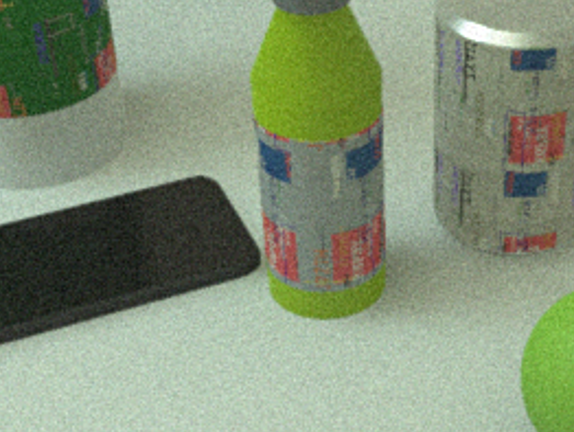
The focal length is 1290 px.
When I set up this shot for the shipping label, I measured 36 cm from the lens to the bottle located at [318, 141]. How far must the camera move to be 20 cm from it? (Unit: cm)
16 cm
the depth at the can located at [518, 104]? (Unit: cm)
38.2 cm
